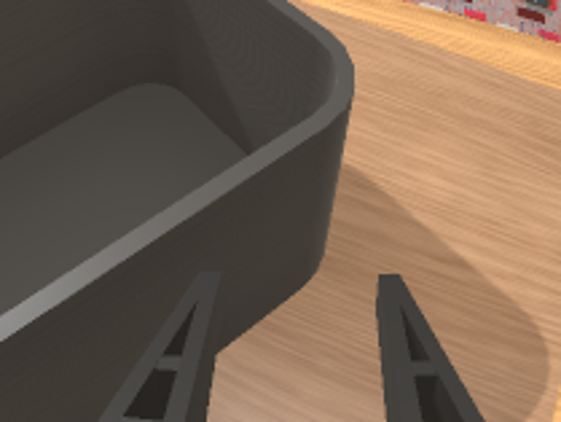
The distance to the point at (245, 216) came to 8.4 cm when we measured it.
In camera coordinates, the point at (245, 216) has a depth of 8.4 cm.
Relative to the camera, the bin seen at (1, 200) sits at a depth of 13 cm.
